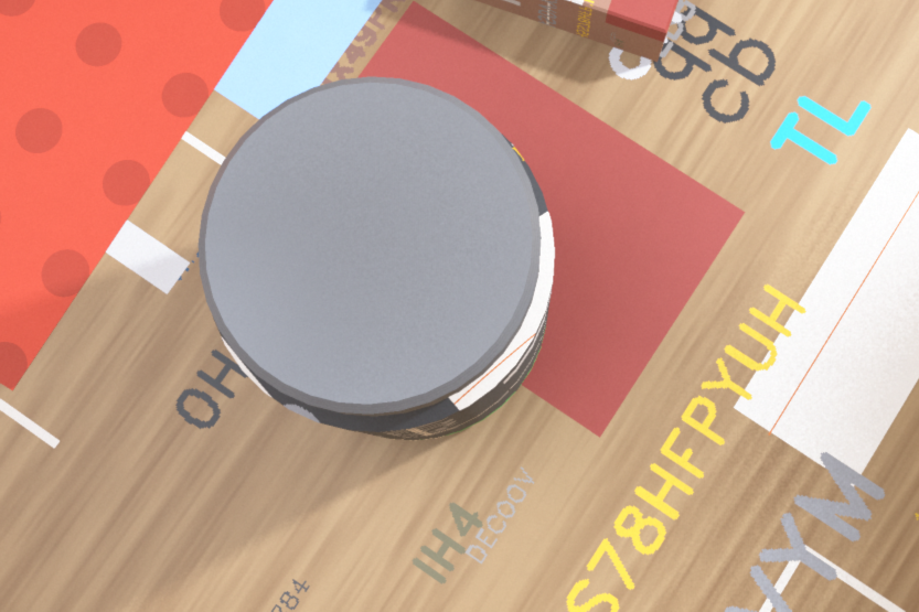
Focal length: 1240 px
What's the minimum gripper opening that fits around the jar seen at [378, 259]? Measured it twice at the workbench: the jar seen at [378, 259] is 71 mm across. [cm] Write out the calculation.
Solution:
Actual size ≈ 7.1 cm (as stated)
So the width is 7.1 cm.
